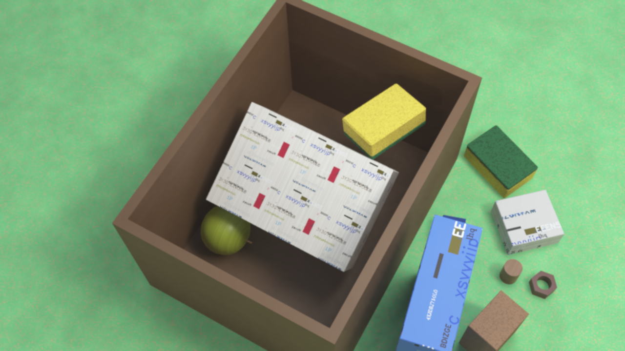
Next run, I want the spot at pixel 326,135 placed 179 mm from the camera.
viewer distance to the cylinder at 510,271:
1072 mm
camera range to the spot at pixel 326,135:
1214 mm
